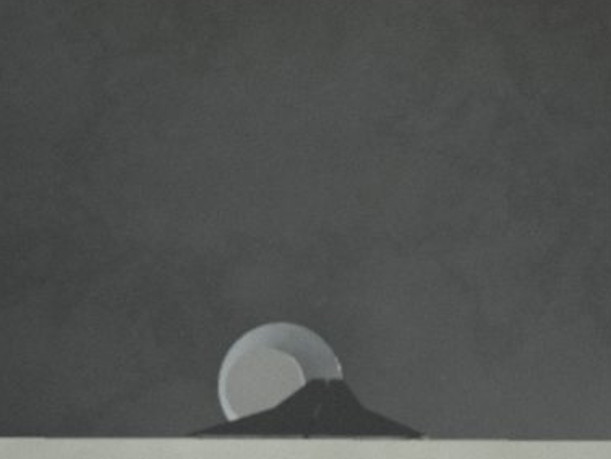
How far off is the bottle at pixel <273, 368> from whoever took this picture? 20.1 cm
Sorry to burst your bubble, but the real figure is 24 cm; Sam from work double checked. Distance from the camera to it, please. 24 cm
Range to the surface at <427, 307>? 43.8 cm
